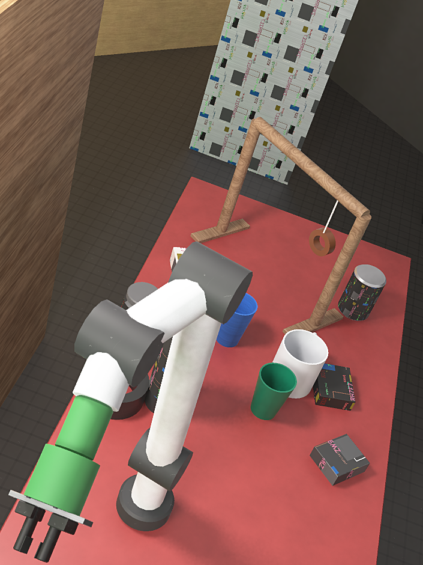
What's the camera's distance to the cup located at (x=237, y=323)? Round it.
About 1.6 metres.
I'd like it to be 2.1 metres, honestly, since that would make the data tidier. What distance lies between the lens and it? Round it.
About 1.6 metres.
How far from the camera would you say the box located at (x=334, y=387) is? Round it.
About 1.6 metres.
